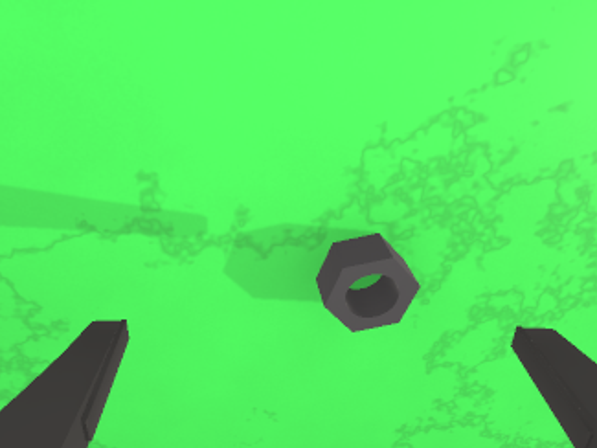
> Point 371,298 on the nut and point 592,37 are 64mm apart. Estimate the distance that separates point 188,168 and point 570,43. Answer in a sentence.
It comes to 72mm.
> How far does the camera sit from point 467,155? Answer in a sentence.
That's 96mm.
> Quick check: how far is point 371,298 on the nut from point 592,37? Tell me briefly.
Straight line: 64mm.
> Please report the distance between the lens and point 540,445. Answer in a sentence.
That's 151mm.
